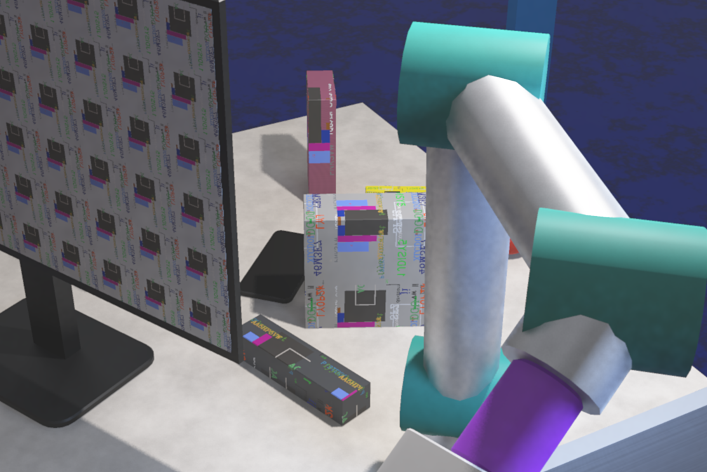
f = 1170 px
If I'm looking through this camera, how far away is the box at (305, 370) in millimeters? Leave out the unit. 1326
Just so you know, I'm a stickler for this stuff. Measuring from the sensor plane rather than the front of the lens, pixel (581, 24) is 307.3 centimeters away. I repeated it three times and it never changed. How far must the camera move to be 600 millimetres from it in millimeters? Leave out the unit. 2473
